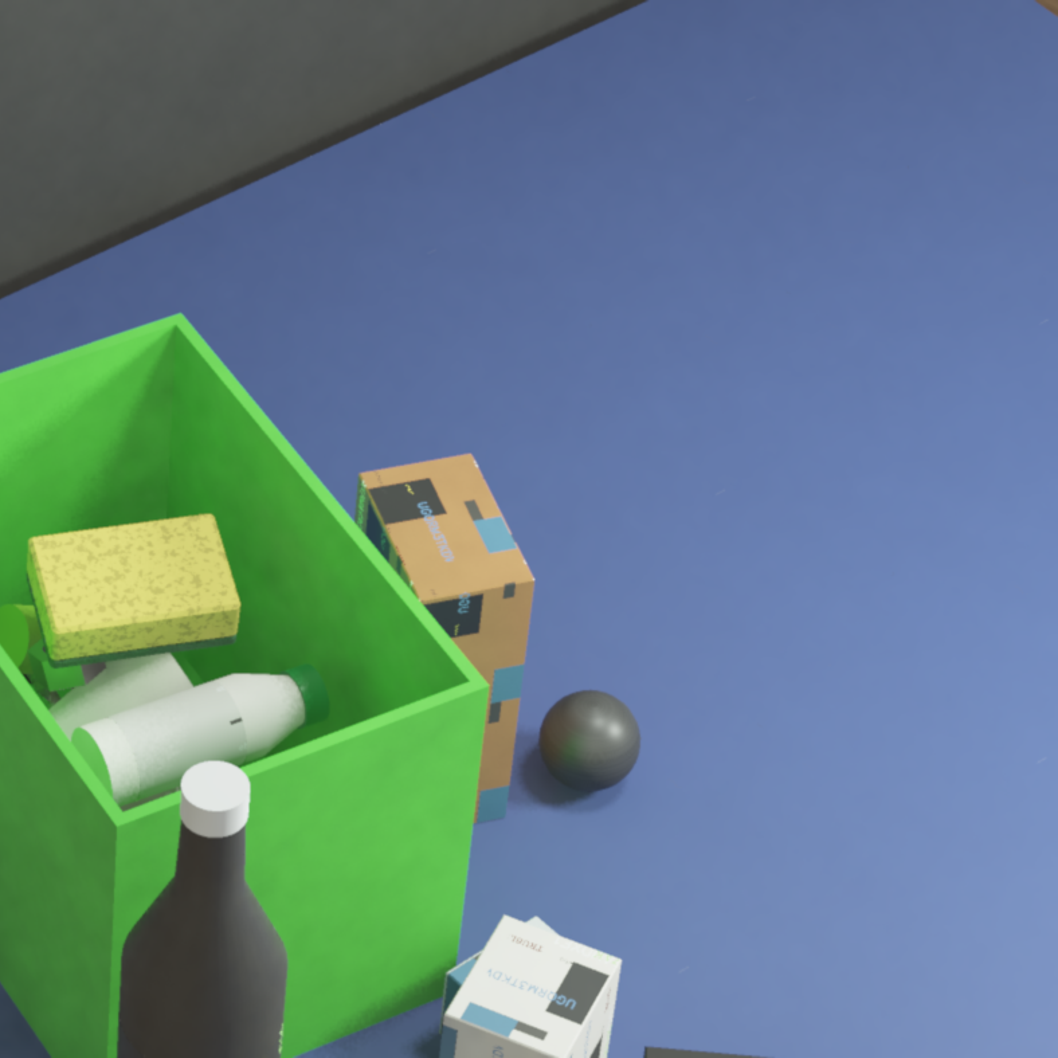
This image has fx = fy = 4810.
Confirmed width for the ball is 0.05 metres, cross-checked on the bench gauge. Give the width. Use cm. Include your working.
Physical span = 5.0 cm (from the question)
Answer: 5.0 cm
